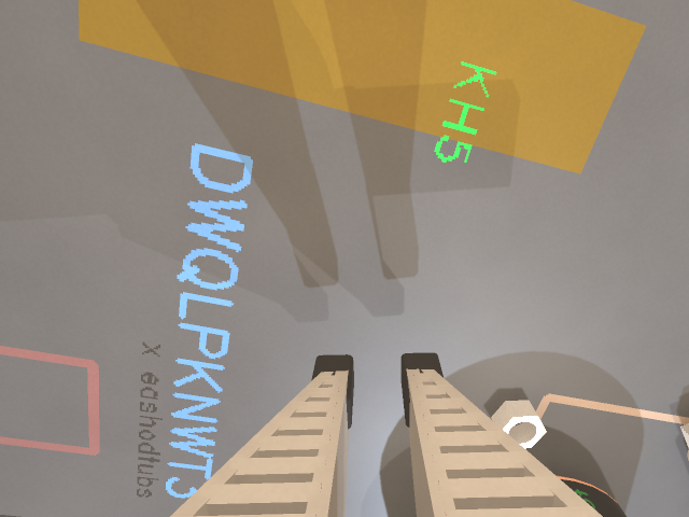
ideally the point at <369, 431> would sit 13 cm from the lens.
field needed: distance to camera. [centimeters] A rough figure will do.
12 cm
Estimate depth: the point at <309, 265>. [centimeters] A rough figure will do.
10 cm
